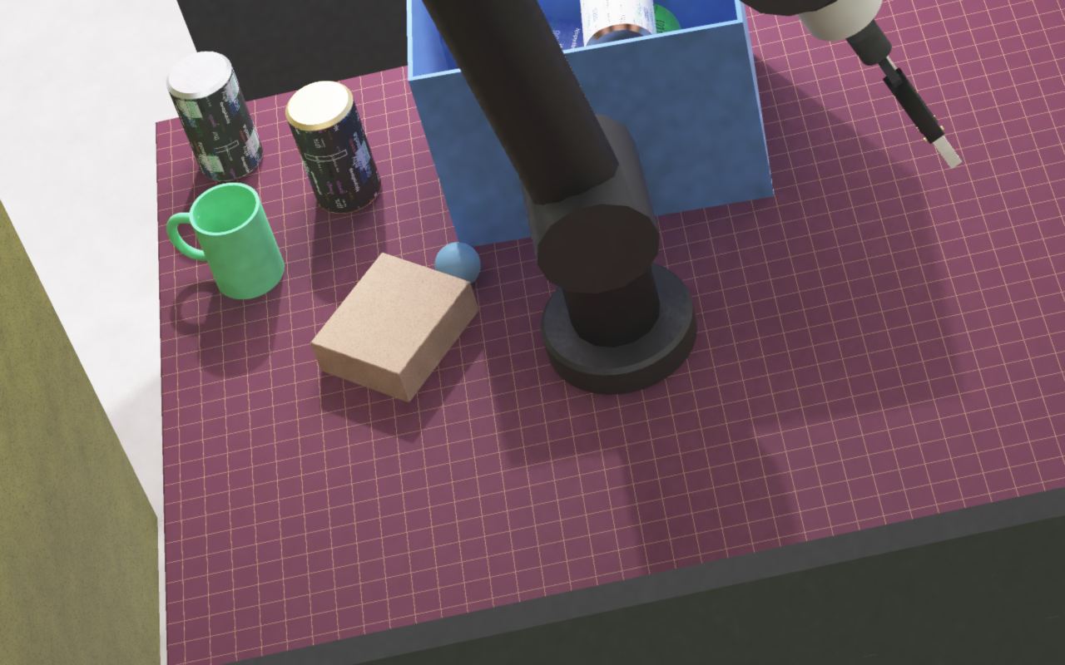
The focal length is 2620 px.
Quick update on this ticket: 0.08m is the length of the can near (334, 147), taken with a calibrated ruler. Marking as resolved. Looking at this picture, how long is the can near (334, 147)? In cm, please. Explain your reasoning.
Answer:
Actual size = 8.0 cm (from the question)
No estimate is needed, so the answer is 8.0 cm.
